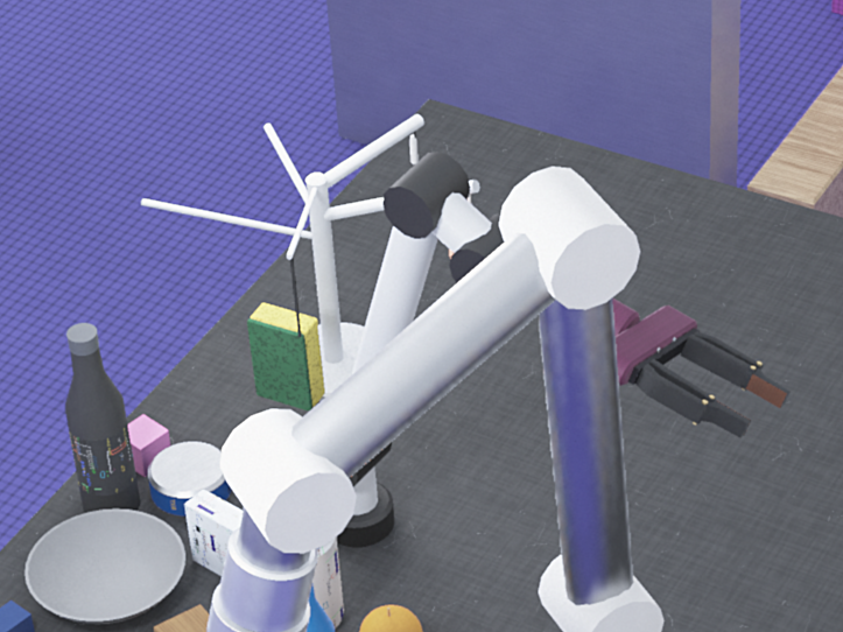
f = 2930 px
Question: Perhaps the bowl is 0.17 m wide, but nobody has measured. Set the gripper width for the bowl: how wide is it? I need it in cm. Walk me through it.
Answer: Depth ≈ 293.4 cm
Endpoints: (26, 566), (183, 566)
Span in pixels = 183 - 26 = 157 px
Actual span = depth × span in pixels / focal length = 293.4 × 157 / 2930 = 15.7 cm
